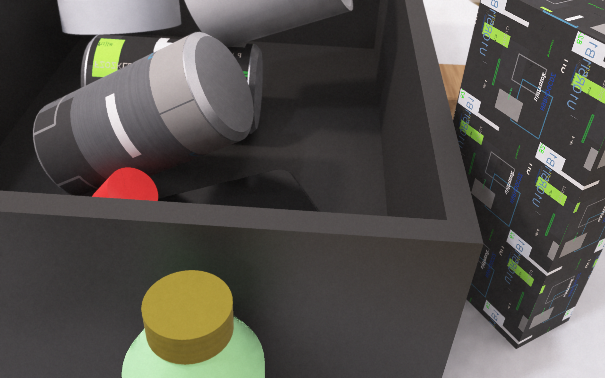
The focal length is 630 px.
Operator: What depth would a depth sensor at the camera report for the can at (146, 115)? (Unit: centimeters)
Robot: about 34.2 cm
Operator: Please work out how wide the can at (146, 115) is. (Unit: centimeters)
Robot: about 6.3 cm
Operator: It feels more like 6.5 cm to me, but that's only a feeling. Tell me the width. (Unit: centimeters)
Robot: about 6.3 cm
